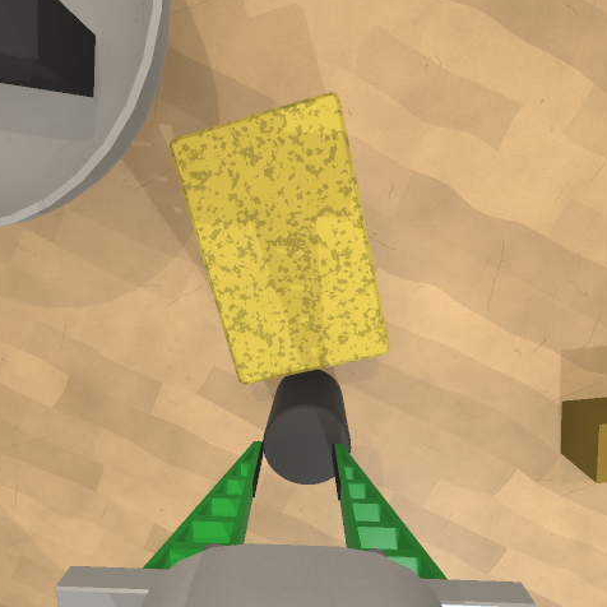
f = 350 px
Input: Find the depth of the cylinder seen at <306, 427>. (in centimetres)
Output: 14.6 cm
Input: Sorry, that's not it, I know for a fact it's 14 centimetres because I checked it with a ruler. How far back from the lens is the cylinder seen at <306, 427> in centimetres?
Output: 14 cm
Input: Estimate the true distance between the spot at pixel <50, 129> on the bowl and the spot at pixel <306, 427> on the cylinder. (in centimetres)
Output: 18.1 cm
